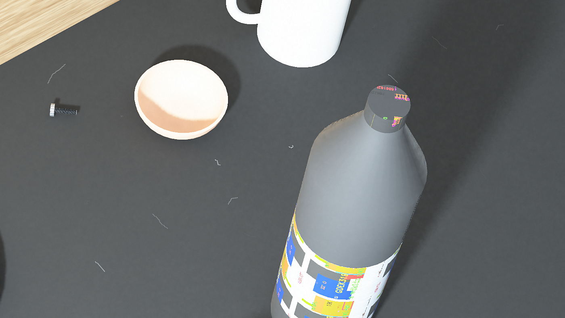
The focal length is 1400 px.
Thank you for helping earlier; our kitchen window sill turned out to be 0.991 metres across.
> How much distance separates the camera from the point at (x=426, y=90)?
Around 1.372 metres
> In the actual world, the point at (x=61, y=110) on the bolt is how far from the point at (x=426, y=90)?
Around 0.356 metres
